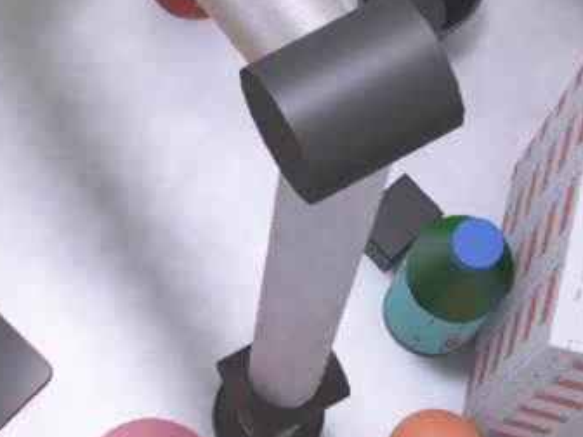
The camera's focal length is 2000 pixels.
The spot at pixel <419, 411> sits 130.6cm from the camera.
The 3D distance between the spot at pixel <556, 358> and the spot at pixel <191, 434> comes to 33cm.
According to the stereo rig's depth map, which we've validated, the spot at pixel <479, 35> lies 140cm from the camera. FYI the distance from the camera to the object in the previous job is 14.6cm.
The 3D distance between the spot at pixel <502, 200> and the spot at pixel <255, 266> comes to 17.5cm.
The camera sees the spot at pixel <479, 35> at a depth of 140cm.
